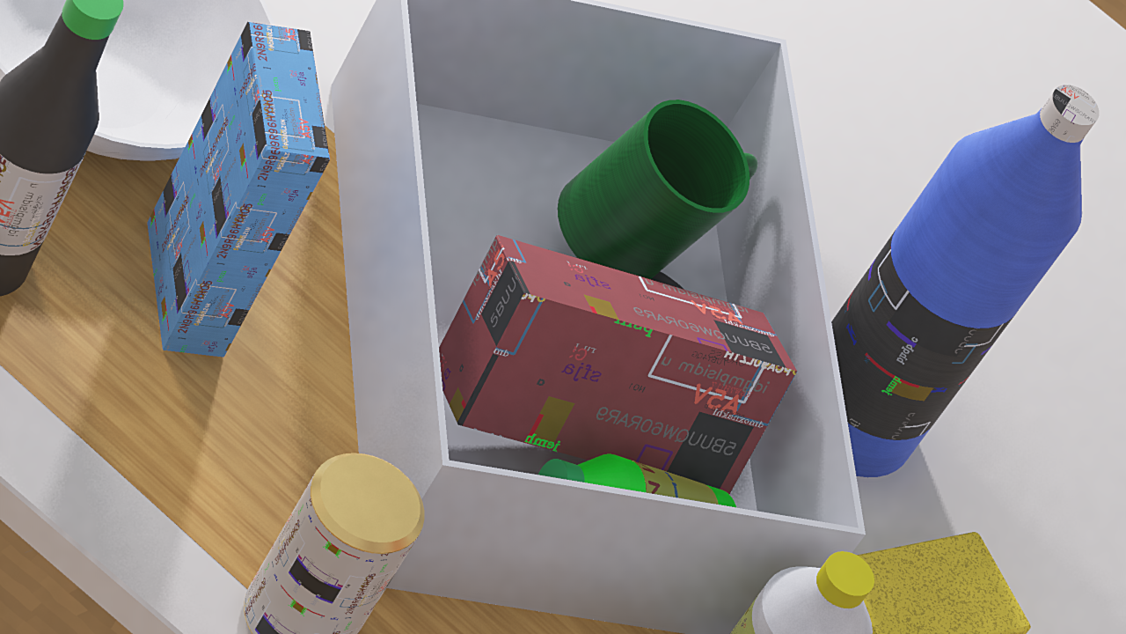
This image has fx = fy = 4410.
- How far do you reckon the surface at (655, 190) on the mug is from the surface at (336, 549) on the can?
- 0.37 metres
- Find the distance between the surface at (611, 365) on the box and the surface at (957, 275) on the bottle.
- 0.21 metres
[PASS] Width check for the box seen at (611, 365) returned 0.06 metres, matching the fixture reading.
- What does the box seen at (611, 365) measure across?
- 0.06 metres
